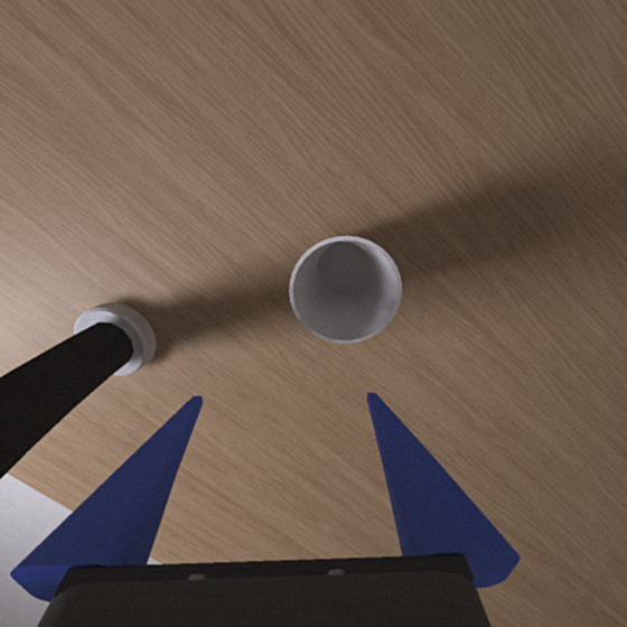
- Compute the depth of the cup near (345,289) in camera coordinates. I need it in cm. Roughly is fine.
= 33
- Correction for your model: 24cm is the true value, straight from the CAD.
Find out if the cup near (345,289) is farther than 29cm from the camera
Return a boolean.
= false
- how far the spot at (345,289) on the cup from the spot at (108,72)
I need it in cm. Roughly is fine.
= 22
